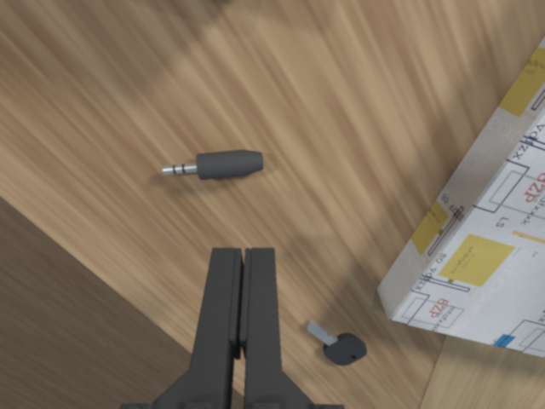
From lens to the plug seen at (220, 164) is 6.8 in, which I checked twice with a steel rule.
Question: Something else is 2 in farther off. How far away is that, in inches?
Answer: It works out to 8.8 in.

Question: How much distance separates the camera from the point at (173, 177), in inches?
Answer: 7.5 in.

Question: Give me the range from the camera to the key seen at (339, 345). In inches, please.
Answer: The camera is 10.1 in from the key seen at (339, 345).

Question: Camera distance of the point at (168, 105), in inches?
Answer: 6.7 in.

